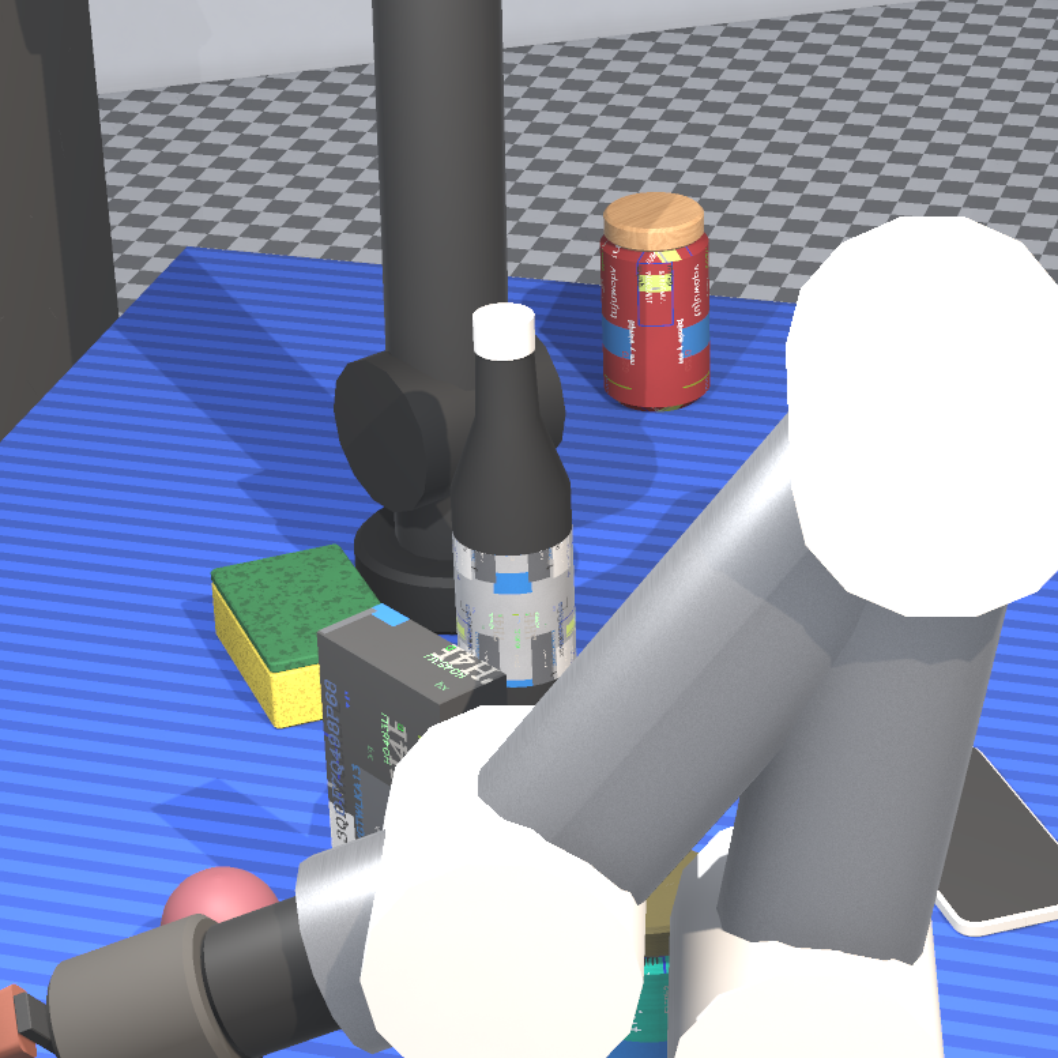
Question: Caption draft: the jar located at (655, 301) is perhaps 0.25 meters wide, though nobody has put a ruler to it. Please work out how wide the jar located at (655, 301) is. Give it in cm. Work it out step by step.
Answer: Depth ≈ 214.0 cm
Endpoints: (602, 302), (708, 301)
Apparent size = √((708 - 602)² + (302 - 301)²) = 106 px
Focal length ≈ 3600 px
Actual size = depth × apparent size / focal length = 214.0 × 106 / 3600 = 6.3 cm
